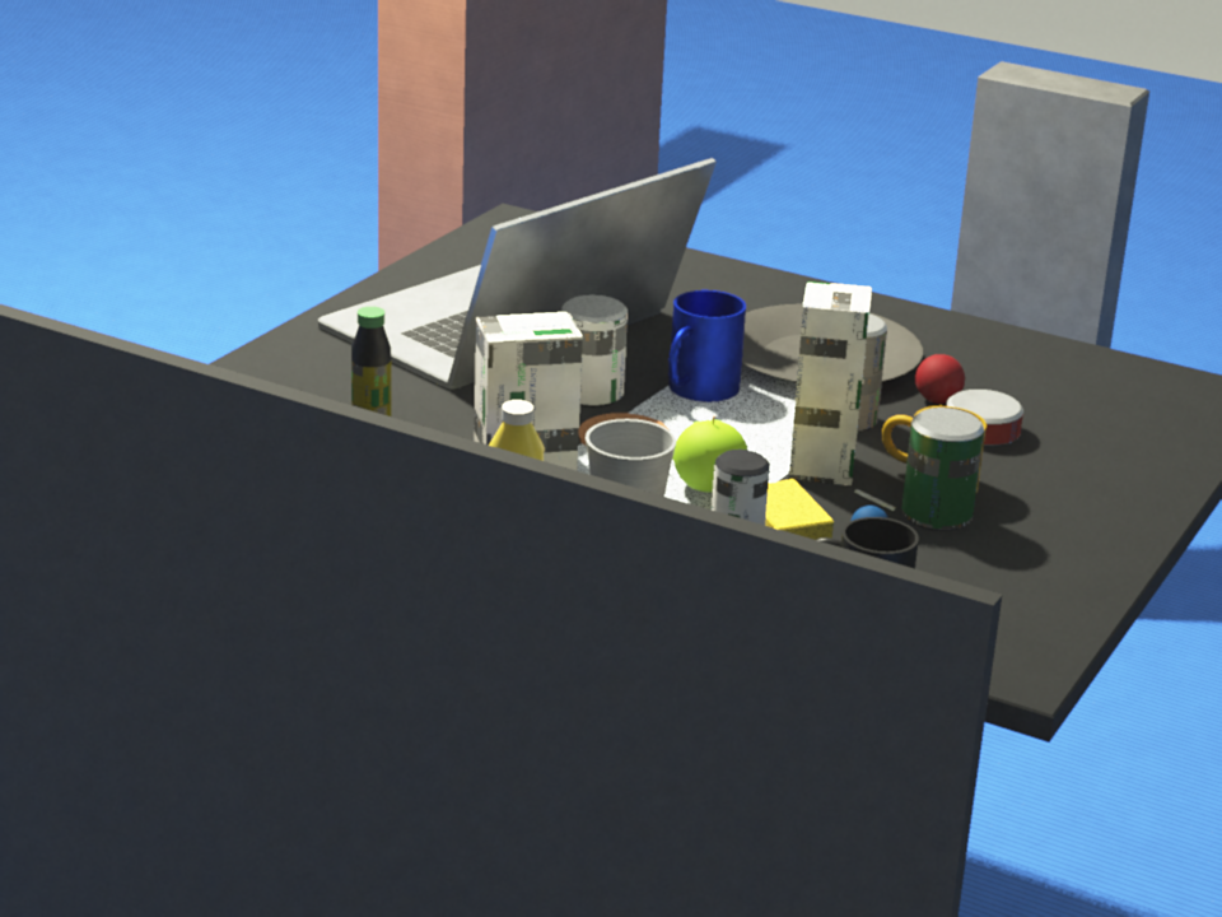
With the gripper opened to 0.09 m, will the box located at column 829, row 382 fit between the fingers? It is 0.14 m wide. no
